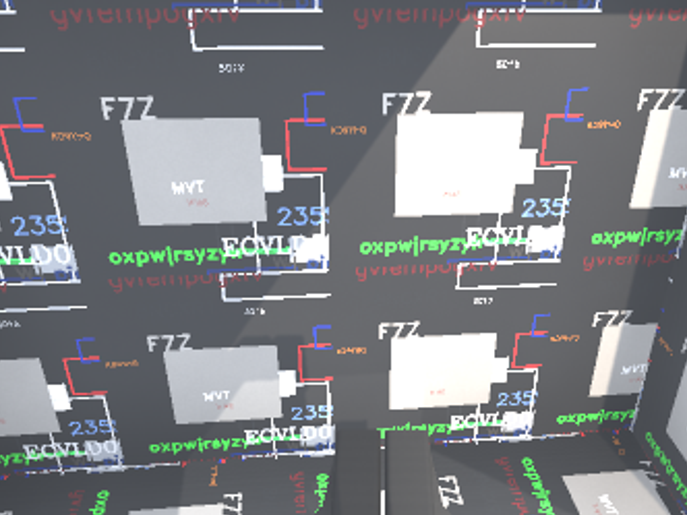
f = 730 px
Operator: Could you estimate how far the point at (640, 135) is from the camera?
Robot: 18.9 cm.
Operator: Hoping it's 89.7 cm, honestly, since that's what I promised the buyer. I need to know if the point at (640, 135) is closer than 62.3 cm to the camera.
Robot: Yep.
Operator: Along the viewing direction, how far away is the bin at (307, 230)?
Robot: 19.4 cm.
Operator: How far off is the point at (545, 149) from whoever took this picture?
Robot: 18.9 cm.
